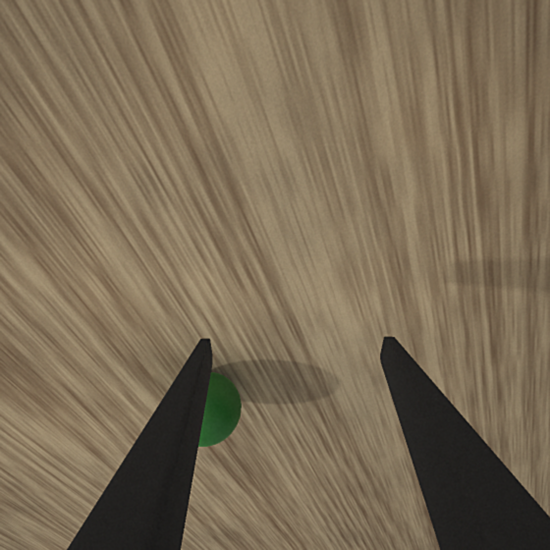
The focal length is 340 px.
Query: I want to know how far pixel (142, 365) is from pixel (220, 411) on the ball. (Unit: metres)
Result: 0.052 m
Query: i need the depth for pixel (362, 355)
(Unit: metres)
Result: 0.175 m
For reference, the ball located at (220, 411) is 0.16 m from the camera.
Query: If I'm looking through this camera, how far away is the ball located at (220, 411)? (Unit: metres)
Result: 0.16 m
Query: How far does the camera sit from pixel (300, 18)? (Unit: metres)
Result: 0.105 m
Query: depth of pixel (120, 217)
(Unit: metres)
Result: 0.139 m
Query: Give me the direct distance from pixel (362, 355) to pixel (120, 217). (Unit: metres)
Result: 0.134 m
